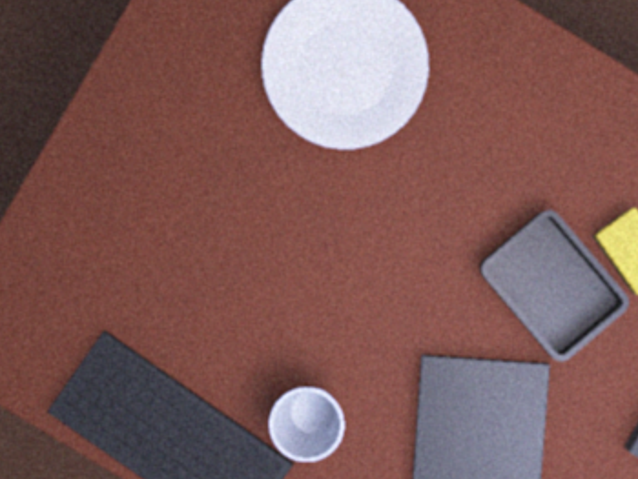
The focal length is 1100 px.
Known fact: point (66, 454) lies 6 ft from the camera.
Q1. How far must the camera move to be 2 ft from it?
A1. 4 ft

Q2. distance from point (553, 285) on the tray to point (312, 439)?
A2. 1 ft

